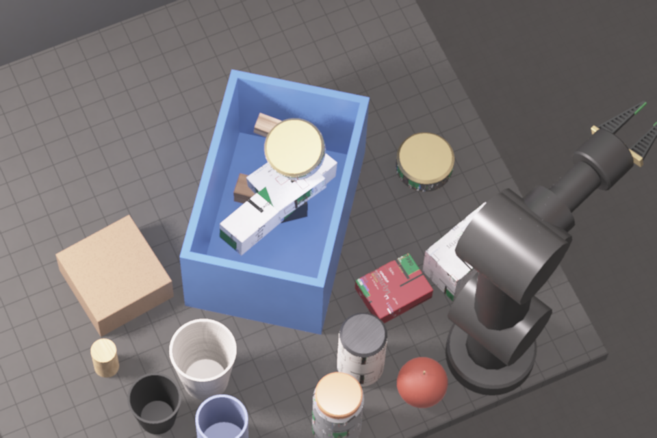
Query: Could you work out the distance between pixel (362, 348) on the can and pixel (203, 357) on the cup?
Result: About 0.25 m
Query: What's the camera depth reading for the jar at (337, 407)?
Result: About 2.74 m
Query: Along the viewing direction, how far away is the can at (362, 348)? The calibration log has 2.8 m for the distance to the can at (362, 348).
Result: 2.8 m
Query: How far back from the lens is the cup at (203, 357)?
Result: About 2.91 m
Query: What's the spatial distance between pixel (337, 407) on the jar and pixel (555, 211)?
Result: About 0.39 m
